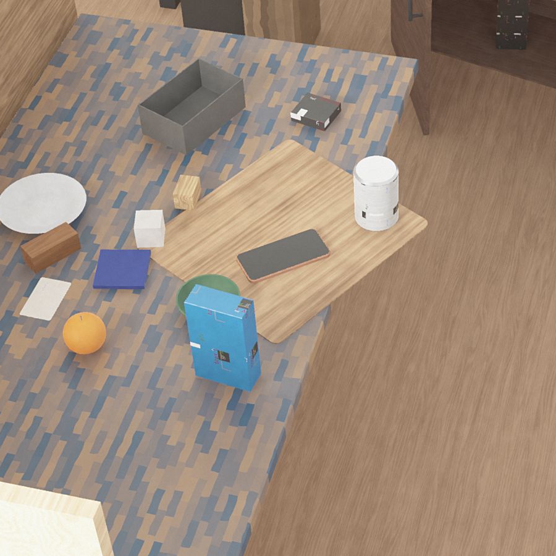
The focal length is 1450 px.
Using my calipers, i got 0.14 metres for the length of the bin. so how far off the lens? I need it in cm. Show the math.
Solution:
Actual size: about 14.0 cm, as given
Edges: (152, 138), (231, 73)
Size in the image = sqrt((231 - 152)^2 + (138 - 73)^2) = 102 px
Distance = focal length * actual size / size in the image = 1450 * 14.0 / 102 = 199.0 cm
